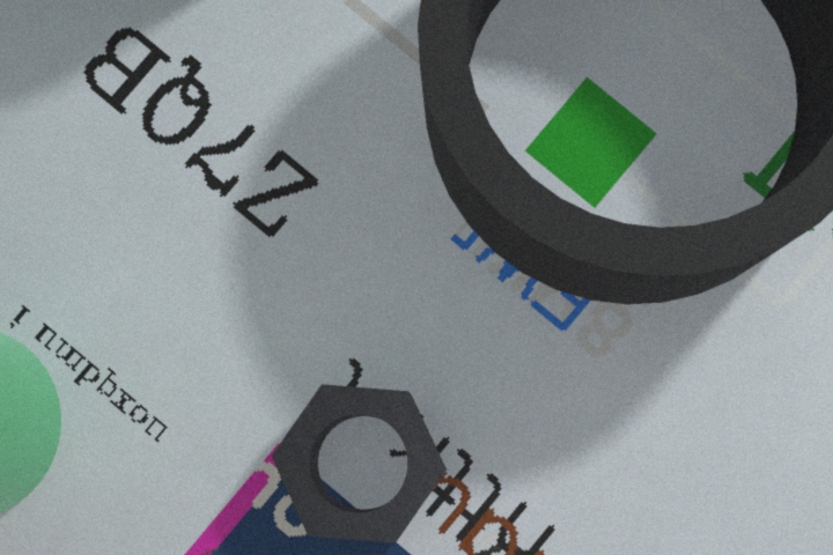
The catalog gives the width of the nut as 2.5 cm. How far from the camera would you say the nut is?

21.6 cm.

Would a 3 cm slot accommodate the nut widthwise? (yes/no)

Yes.

